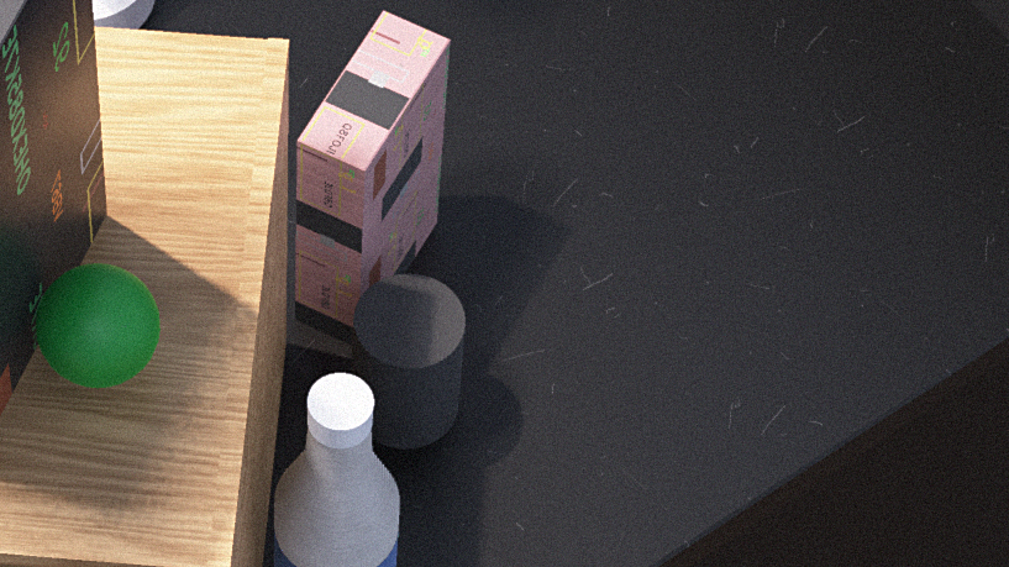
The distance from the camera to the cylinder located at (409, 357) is 1.84 m.
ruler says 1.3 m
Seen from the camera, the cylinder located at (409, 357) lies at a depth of 1.3 m.
